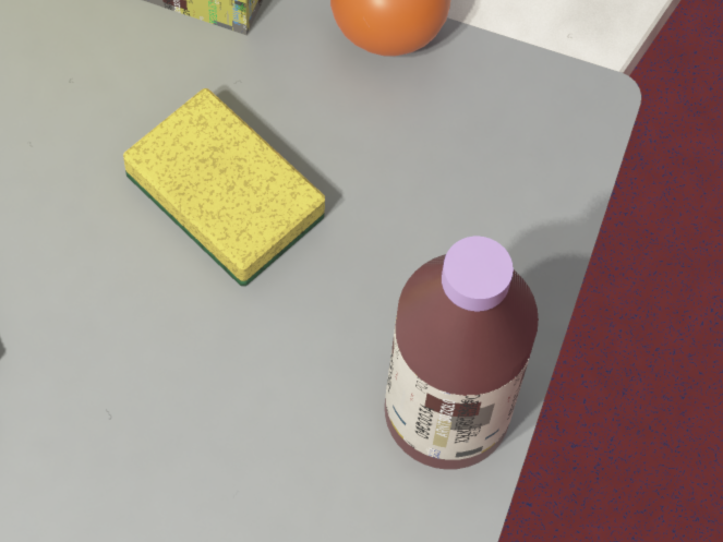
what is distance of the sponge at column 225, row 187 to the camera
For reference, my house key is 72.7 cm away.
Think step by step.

Physical size ≈ 9.8 cm
Endpoints: (160, 123), (289, 247)
Apparent size = sqrt((289 - 160)^2 + (247 - 123)^2) = 179 px
Focal length ≈ 1910 px
Distance = focal length * physical size / apparent size = 1910 * 9.8 / 179 = 104.6 cm
